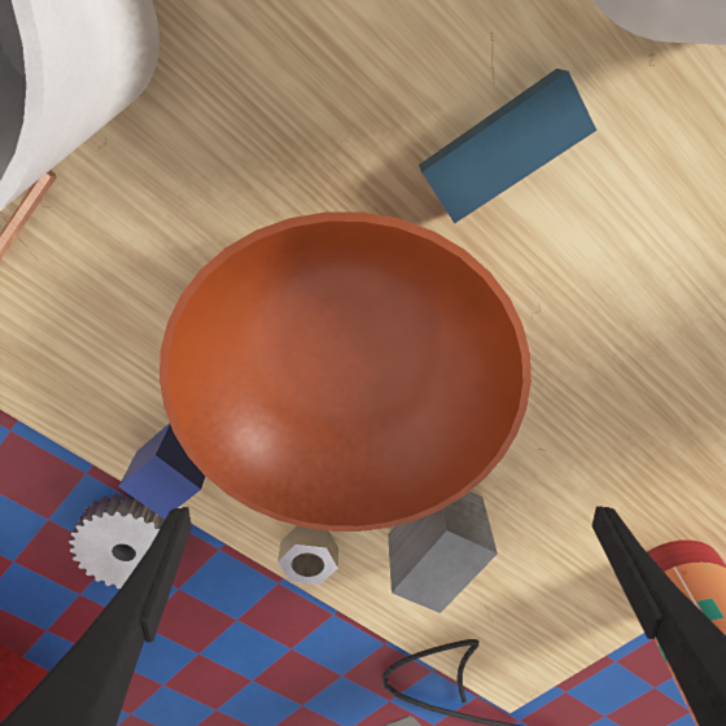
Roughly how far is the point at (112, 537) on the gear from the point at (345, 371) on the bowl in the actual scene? Approx. 14.2 cm.
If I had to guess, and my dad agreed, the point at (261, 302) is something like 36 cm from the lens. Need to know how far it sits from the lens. Approx. 24.1 cm.
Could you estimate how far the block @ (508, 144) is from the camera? Approx. 20.7 cm.
